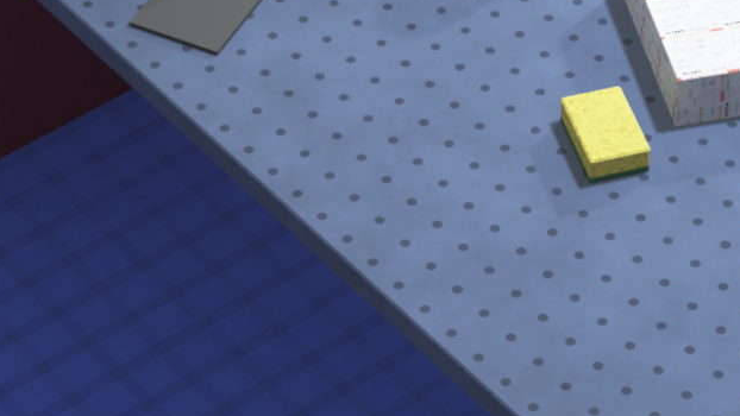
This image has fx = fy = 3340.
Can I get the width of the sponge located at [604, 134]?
0.06 m

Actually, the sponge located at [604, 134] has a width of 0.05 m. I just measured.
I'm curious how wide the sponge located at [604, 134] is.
0.05 m

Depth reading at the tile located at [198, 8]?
2.43 m

